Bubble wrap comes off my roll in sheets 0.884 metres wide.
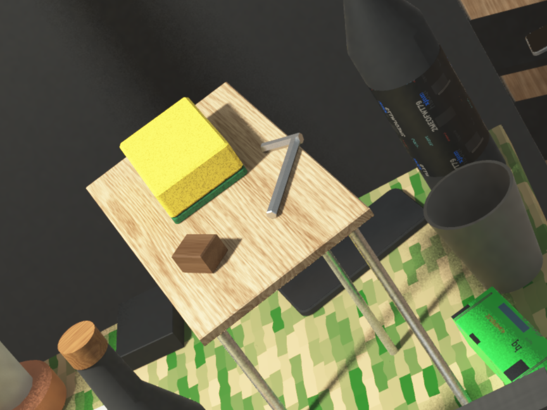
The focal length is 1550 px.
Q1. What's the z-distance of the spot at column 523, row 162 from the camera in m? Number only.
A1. 1.967

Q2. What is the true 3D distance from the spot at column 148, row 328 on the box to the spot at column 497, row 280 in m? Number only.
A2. 0.384

